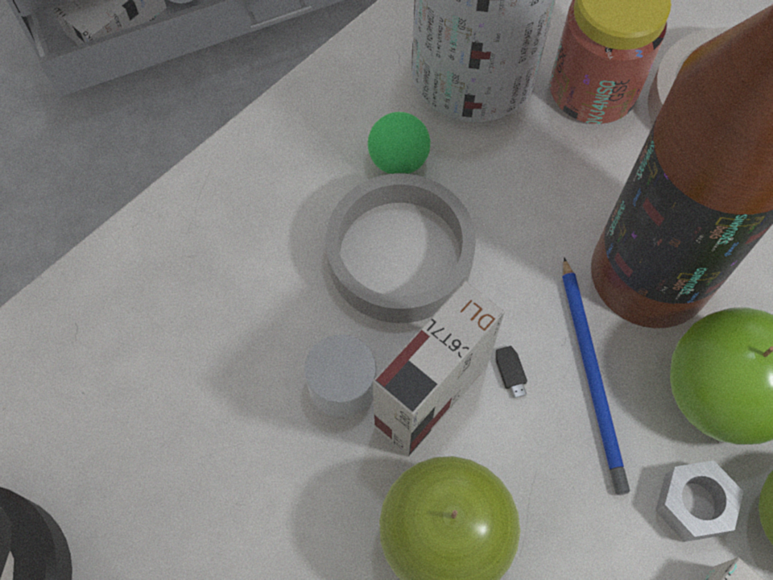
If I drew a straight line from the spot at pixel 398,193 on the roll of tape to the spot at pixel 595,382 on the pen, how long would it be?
approx 16.9 cm

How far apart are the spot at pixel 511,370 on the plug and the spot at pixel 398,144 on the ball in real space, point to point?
roughly 15.5 cm

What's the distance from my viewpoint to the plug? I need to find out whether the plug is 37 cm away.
It's 55.9 cm away.

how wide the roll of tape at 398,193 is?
That'd be about 9 cm.

